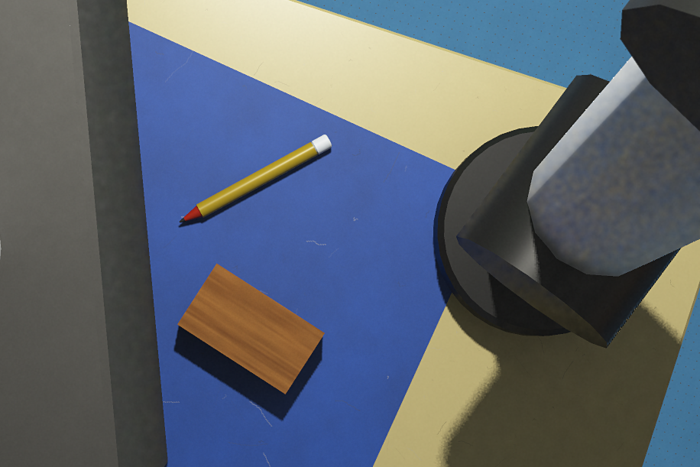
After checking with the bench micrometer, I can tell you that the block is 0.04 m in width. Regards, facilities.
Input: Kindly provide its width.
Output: 0.04 m
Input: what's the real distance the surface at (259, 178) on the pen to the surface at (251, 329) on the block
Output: 0.09 m
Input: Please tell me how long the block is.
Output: 0.07 m
